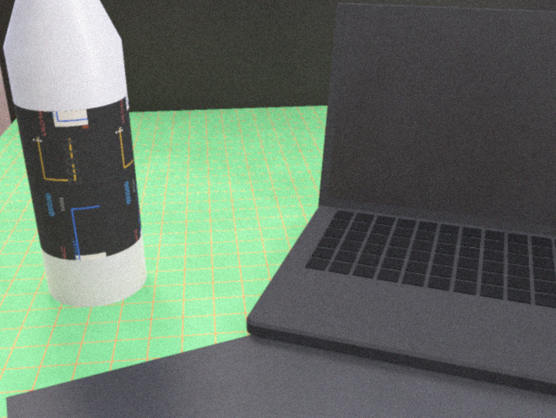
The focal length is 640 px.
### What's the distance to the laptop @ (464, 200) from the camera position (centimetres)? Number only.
56.7

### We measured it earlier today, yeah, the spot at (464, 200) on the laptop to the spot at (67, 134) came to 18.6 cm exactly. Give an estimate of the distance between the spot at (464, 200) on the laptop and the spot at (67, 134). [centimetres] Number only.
18.6

